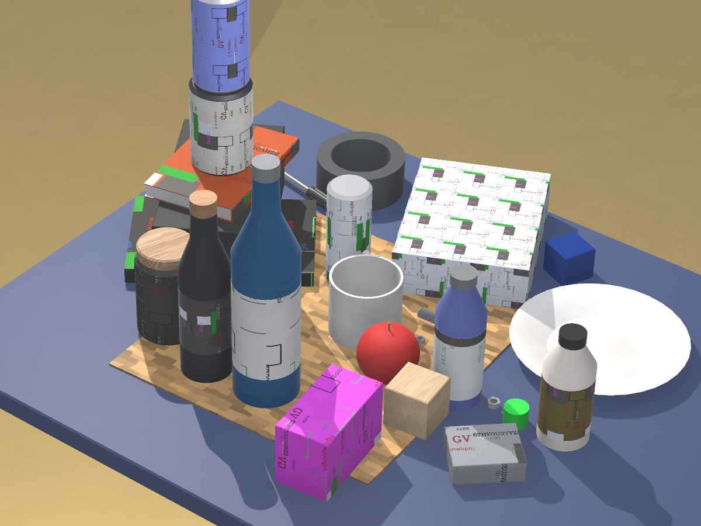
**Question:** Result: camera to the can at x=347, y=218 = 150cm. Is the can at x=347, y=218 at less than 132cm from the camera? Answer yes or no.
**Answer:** no

